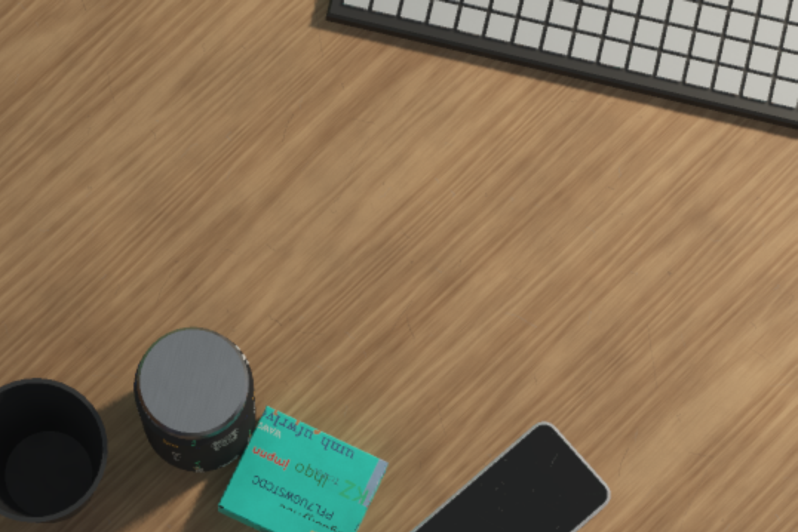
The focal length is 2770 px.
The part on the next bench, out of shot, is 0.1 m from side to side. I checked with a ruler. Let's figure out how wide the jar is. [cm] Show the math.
Distance: about 164.7 cm
Endpoints: (136, 405), (254, 393)
Size in the image = sqrt((254 - 136)^2 + (405 - 393)^2) = 119 px
Actual size = distance * size in the image / focal length = 164.7 * 119 / 2770 = 7.1 cm
